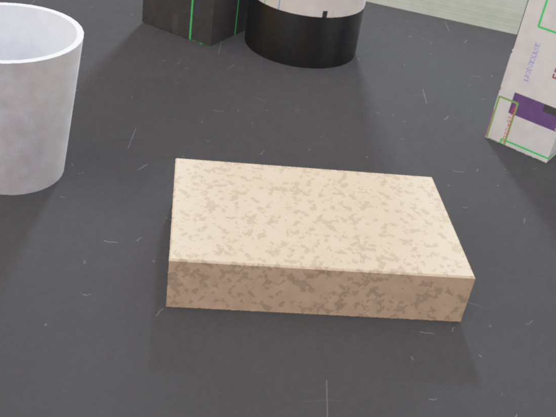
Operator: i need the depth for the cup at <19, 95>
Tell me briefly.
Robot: The scene depth at the cup at <19, 95> is 0.375 metres.
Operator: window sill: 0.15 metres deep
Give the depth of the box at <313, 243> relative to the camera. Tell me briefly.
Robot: The depth of the box at <313, 243> is 0.366 metres.
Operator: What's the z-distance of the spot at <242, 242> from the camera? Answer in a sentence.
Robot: The z-distance from the camera to the spot at <242, 242> is 0.359 metres.
